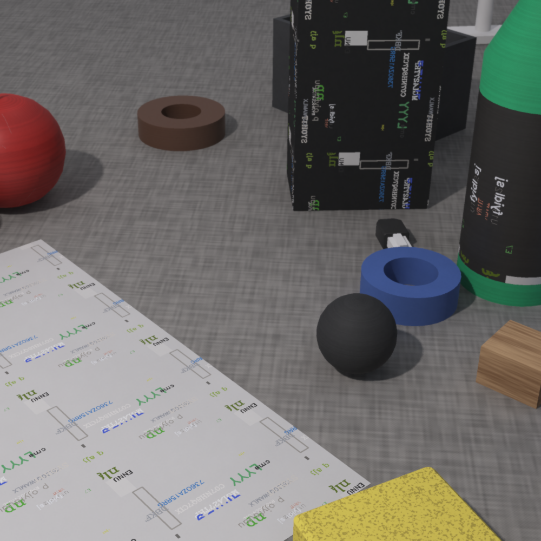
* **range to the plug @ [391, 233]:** 62 cm
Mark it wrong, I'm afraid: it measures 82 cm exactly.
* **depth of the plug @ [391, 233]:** 82 cm
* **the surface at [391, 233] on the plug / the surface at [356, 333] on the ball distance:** 20 cm
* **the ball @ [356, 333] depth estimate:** 64 cm
